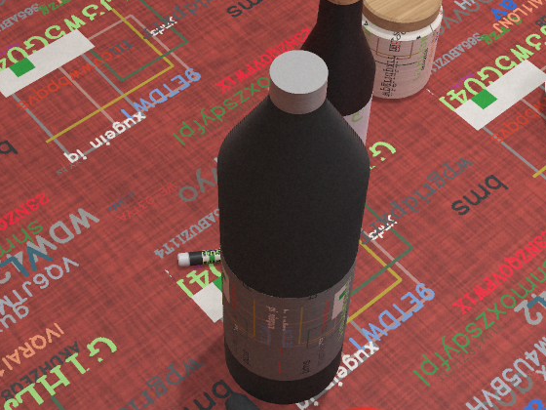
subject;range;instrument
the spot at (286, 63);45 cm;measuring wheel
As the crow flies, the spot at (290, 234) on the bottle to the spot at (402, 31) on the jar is 27.9 cm.
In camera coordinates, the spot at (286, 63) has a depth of 45 cm.
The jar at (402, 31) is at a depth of 71.8 cm.
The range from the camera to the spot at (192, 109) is 76.8 cm.
